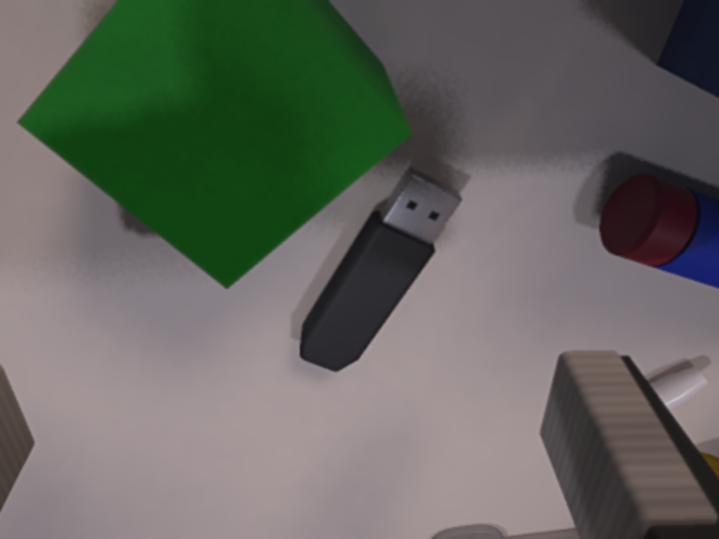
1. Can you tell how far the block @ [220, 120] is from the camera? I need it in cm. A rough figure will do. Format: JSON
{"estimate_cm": 8}
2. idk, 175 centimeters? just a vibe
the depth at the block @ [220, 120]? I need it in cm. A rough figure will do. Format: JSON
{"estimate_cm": 8}
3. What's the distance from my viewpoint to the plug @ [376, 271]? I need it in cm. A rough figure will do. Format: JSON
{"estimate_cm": 13}
